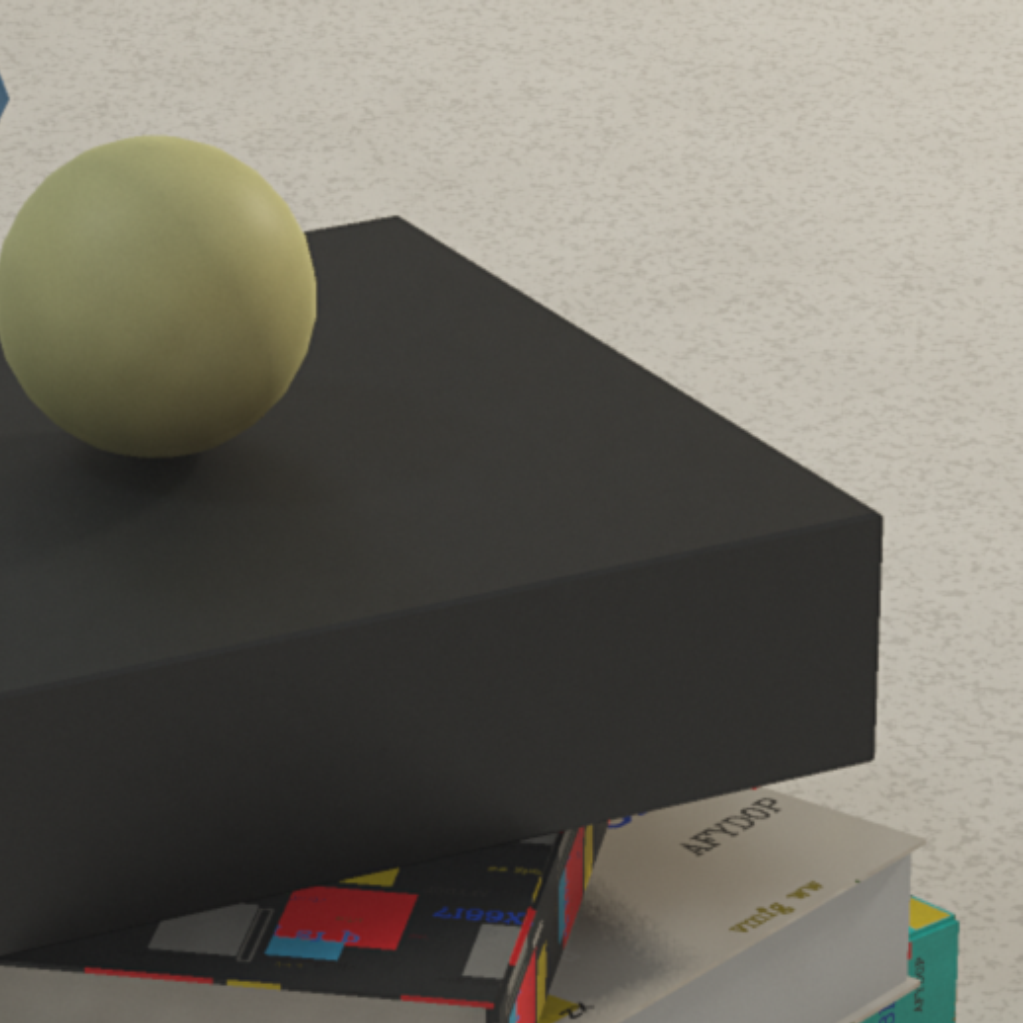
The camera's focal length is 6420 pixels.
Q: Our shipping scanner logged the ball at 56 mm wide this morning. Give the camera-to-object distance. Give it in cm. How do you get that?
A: Actual size = 5.6 cm (from the question)
Edge pixels: (41, 183), (268, 409)
Apparent size = sqrt((268 - 41)^2 + (409 - 183)^2) = 320 px
Distance from the camera = focal length * actual size / apparent size = 6420 * 5.6 / 320 = 112.3 cm
